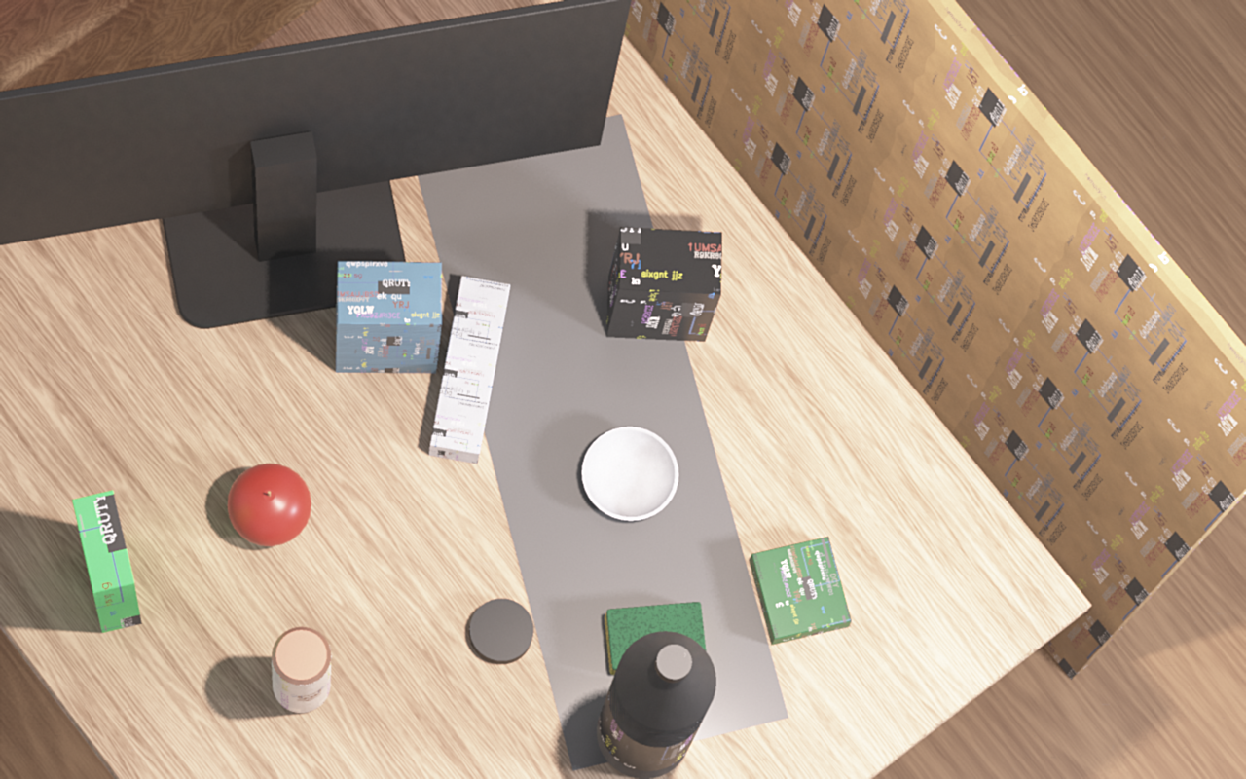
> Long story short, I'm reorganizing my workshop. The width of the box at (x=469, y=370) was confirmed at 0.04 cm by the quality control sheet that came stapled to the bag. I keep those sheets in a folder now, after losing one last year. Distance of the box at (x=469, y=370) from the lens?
3.67 meters
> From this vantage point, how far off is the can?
3.49 meters
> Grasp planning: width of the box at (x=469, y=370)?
It looks closer to 0.04 meters, so I'd double-check that 0.04 cm.
